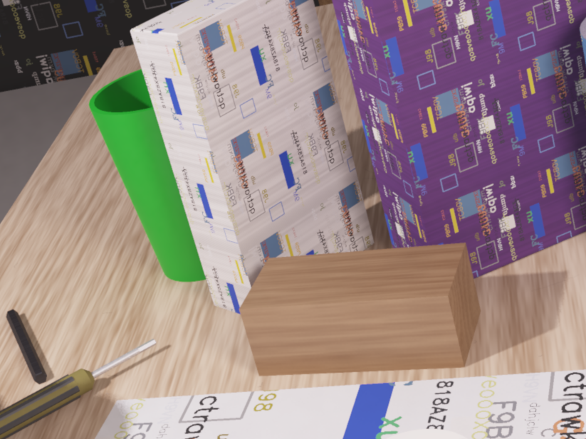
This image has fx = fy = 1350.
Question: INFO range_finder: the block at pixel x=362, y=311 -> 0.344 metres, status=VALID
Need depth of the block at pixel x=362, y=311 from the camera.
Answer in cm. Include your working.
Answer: Distance ≈ 34.4 cm (as stated)
Answer: 34.4 cm
